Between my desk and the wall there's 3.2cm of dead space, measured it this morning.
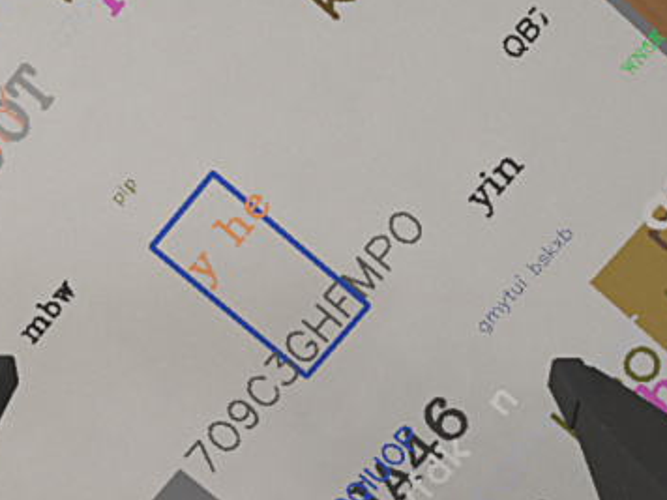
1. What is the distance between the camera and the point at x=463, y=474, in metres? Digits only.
0.214
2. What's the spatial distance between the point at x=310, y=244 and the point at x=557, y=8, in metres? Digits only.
0.083
